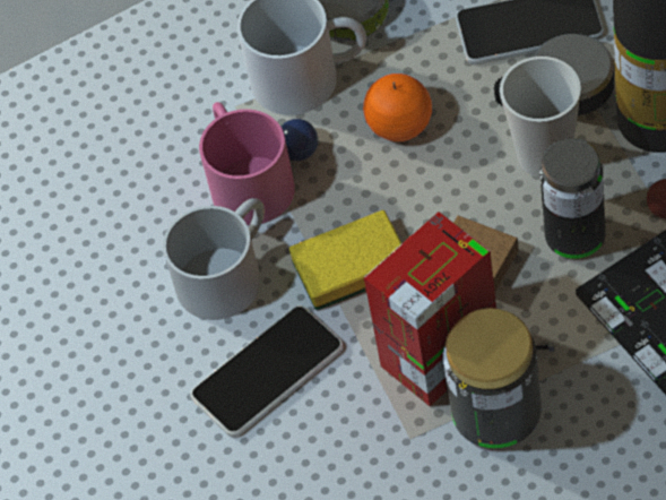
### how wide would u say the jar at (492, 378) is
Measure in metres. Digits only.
0.08

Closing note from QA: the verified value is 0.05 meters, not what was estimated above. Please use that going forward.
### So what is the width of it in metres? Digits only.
0.05

